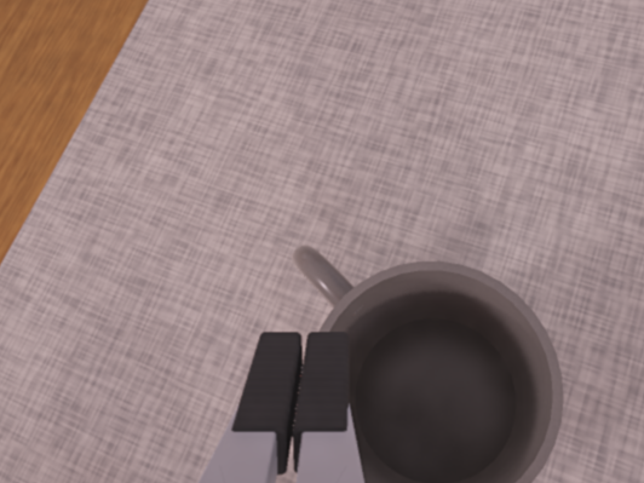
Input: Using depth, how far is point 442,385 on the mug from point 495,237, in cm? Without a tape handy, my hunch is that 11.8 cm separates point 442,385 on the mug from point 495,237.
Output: 7.4
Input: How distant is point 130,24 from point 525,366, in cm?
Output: 147.7
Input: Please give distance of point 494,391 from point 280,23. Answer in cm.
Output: 23
